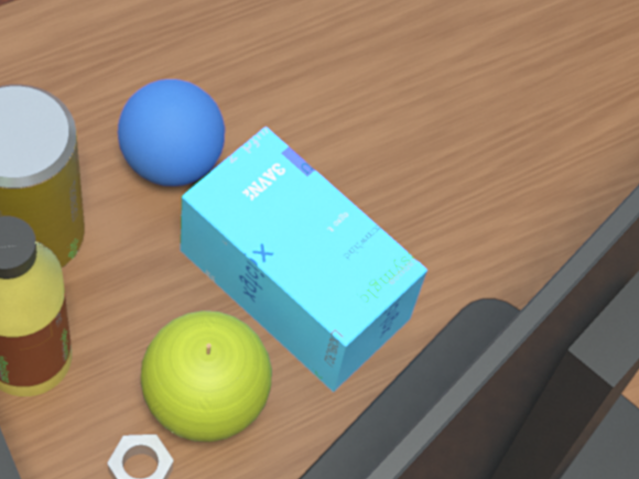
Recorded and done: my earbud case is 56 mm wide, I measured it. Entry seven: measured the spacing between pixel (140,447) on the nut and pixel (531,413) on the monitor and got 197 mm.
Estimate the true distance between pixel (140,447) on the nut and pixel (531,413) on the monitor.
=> The segment joining pixel (140,447) on the nut and pixel (531,413) on the monitor has a length of 197 mm.
